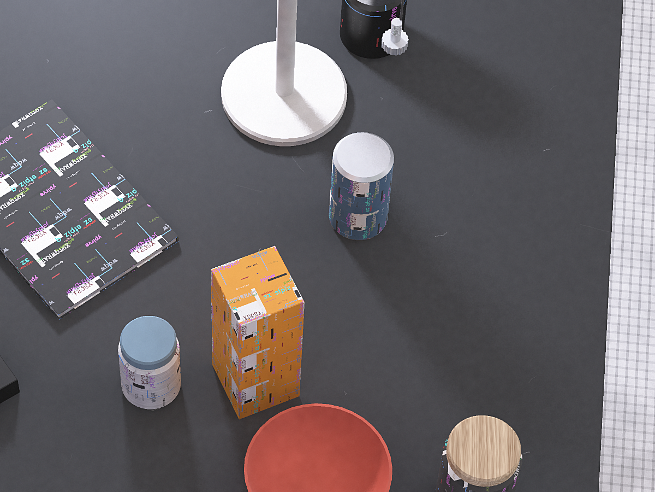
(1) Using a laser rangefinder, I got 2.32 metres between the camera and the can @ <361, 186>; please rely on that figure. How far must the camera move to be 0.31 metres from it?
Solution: 2.01 metres
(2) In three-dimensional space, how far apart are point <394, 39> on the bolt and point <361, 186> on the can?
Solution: 0.16 metres
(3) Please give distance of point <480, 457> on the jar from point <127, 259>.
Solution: 0.49 metres
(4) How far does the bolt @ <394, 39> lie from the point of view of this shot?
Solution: 2.34 metres
